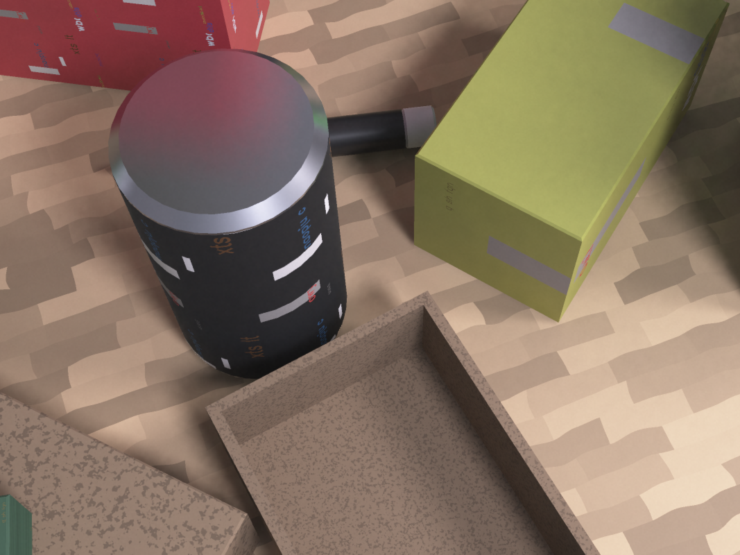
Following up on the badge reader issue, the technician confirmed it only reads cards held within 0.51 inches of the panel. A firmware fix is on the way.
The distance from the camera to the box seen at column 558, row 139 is 15.5 inches.
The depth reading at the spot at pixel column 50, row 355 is 17.1 inches.
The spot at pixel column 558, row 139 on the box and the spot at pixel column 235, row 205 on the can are 5.1 inches apart.
